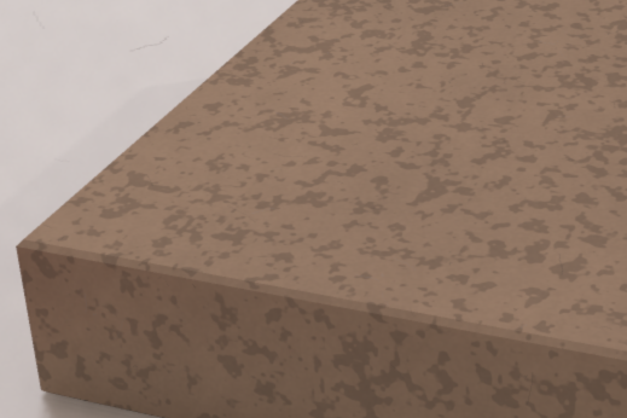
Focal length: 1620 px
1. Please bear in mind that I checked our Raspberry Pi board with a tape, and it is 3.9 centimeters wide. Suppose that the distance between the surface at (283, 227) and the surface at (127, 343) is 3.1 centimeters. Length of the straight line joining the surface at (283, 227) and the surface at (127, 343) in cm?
3.1 centimeters
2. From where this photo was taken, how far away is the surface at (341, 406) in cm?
24.7 centimeters
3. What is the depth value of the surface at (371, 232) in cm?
25.5 centimeters
